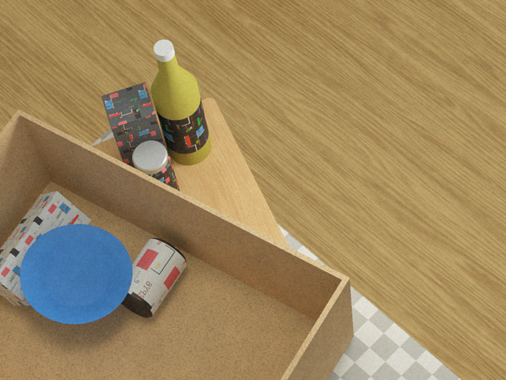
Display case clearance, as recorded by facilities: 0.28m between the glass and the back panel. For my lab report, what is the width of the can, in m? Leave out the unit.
0.07
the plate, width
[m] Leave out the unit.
0.18
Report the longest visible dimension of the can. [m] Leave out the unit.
0.12
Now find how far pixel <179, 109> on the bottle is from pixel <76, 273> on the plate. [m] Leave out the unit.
0.31
